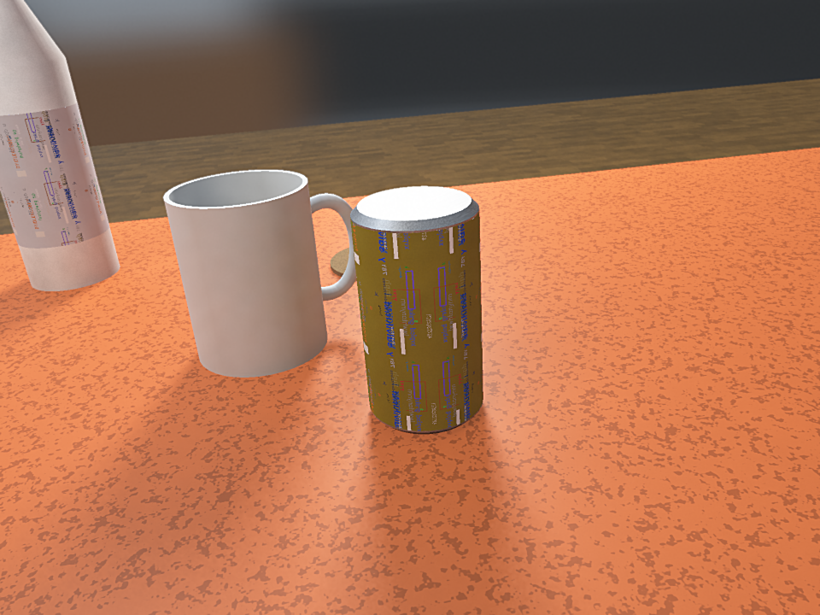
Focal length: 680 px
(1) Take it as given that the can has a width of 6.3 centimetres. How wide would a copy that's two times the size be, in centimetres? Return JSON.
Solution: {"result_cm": 12.6}
